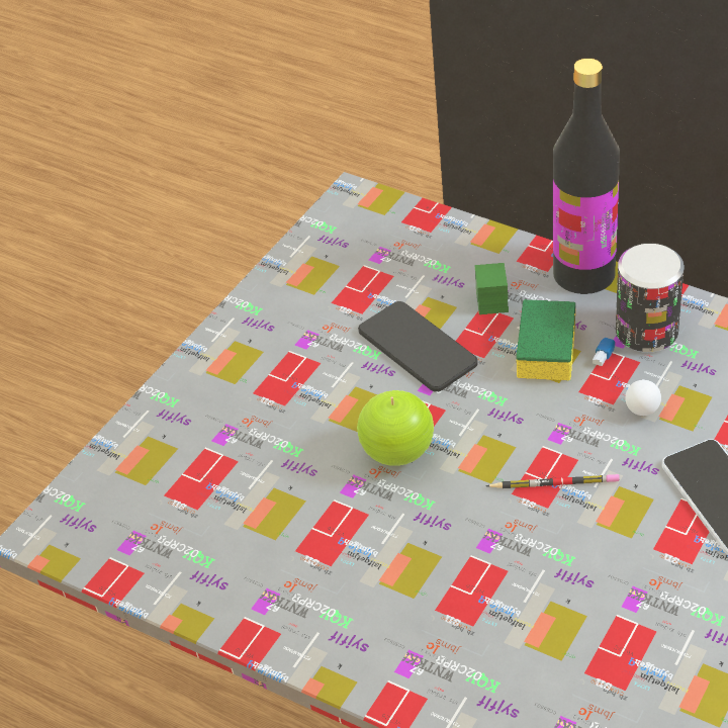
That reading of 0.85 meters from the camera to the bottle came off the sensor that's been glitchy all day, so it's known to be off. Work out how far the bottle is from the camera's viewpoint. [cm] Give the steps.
Physical size ~ 7.3 cm
Edges: (553, 176), (618, 176)
Apparent size = 618 - 553 = 65 px
Focal length ~ 1480 px
Distance = focal length * physical size / apparent size = 1480 * 7.3 / 65 = 166.2 cm
